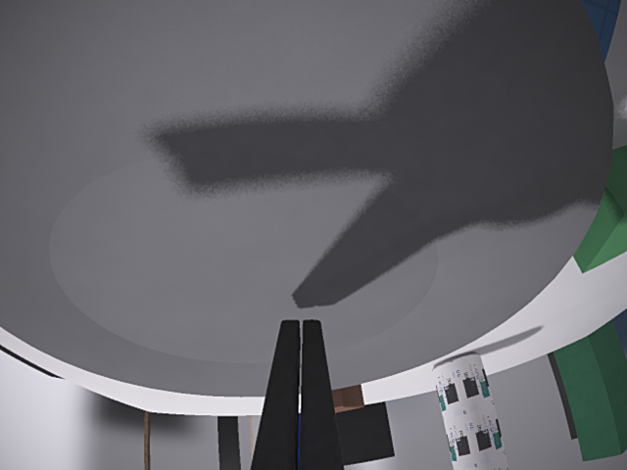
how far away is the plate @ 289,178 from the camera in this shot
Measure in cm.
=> 6.5 centimeters
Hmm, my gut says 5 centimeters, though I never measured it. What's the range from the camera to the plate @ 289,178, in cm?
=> 6.5 centimeters
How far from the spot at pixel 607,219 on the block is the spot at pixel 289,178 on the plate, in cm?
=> 10 centimeters
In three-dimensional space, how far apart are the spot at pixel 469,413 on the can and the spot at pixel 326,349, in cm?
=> 17.7 centimeters
